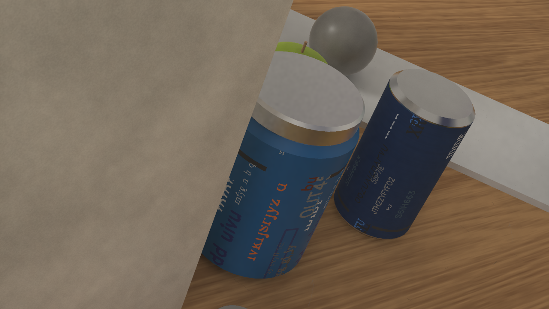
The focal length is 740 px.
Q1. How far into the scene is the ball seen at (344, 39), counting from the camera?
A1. 0.692 m

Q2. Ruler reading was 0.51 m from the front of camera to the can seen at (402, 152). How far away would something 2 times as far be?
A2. 1.02 m

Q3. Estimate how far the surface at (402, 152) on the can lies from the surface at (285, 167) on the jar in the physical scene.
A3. 0.116 m

